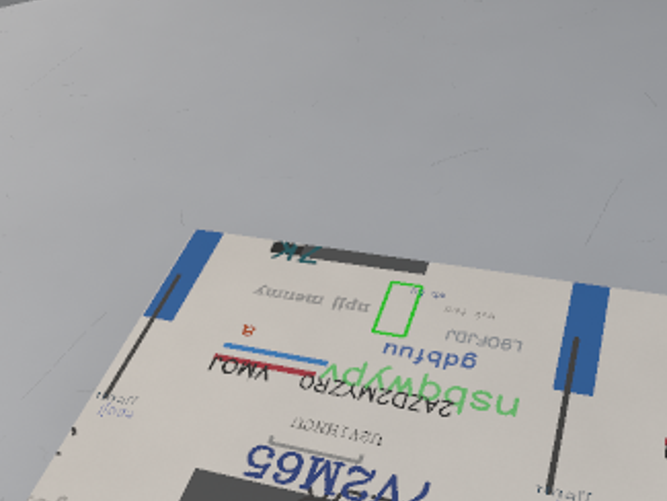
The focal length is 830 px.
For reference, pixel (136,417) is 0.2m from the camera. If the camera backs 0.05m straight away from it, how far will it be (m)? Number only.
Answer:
0.25
